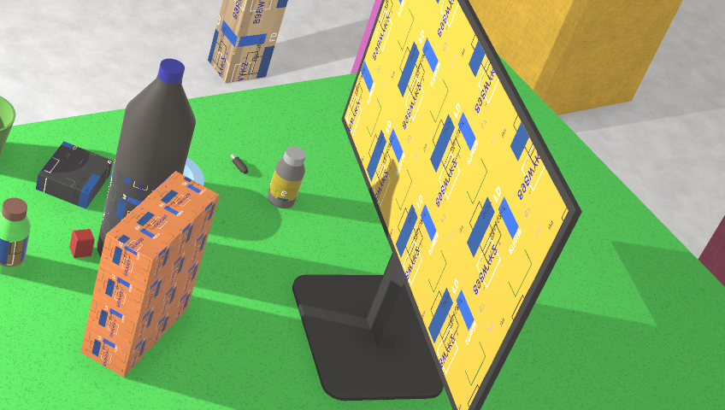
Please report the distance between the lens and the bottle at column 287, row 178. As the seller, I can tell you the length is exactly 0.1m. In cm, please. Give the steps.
Real size = 10.0 cm (from the question)
Edges: (277, 207), (297, 147)
Size in the image = √((297 - 277)² + (207 - 147)²) = 63 px
Focal length ≈ 1350 px
Distance = focal length × real size / size in the image = 1350 × 10.0 / 63 = 214.3 cm
